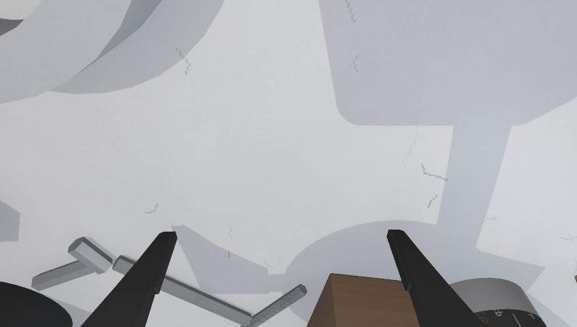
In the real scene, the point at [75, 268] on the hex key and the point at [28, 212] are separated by 3 centimetres, point to point.
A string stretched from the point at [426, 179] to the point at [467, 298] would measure 7 centimetres.
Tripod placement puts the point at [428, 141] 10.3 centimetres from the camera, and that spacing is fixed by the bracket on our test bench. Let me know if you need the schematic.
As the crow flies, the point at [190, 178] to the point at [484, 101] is 9.7 centimetres.
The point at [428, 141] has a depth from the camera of 10.3 centimetres.
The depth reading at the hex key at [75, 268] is 13.4 centimetres.
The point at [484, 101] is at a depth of 9.5 centimetres.
